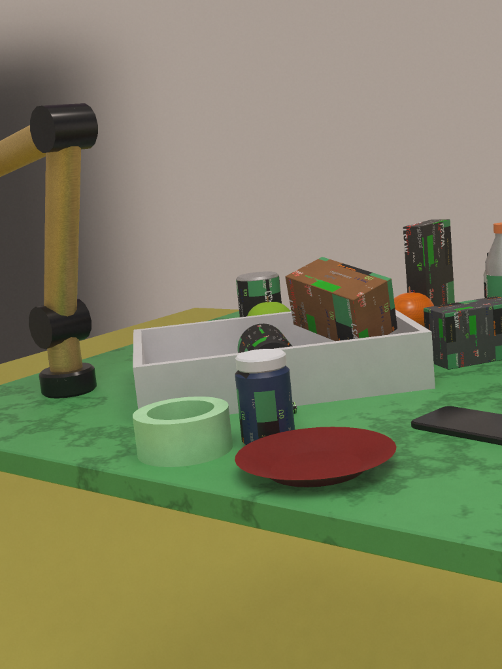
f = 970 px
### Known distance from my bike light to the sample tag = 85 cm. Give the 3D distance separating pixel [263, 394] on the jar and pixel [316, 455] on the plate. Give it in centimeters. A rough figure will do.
approx. 9 cm

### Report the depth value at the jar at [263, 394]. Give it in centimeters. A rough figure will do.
approx. 105 cm

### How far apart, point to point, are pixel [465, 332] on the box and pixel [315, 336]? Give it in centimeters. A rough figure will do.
approx. 24 cm

